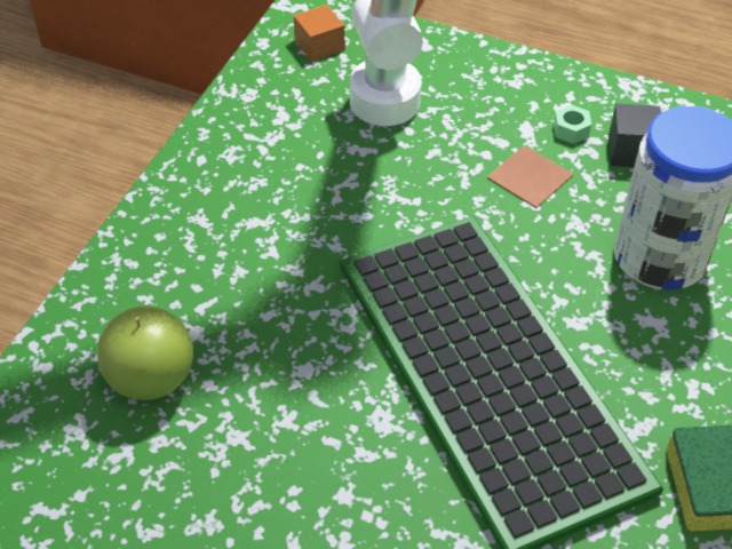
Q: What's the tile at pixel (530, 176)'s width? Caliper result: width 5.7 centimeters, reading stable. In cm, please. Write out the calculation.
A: True span ≈ 5.7 cm (given)
Answer: 5.7 cm
